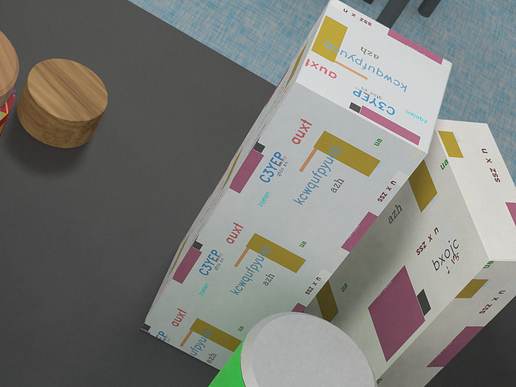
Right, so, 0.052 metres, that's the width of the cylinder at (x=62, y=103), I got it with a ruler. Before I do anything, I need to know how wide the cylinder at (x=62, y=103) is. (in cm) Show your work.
Real size ~ 5.2 cm (as stated)
So the width is 5.2 cm.
